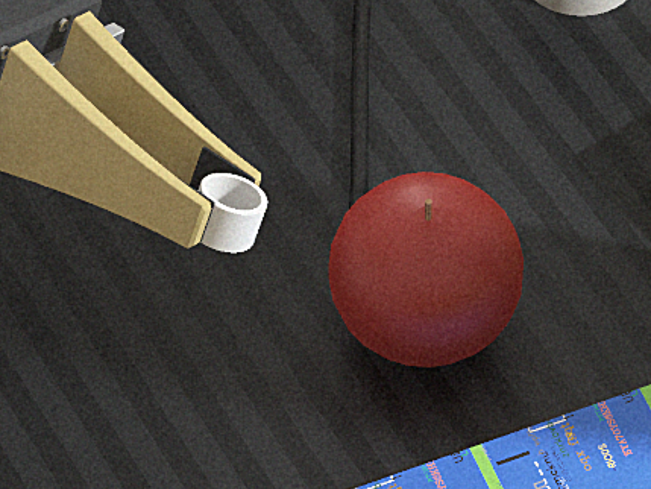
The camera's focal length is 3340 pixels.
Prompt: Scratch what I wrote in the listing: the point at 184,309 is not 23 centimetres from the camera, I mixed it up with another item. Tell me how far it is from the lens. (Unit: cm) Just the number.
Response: 125.1

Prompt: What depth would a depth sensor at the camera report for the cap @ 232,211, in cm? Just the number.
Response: 111

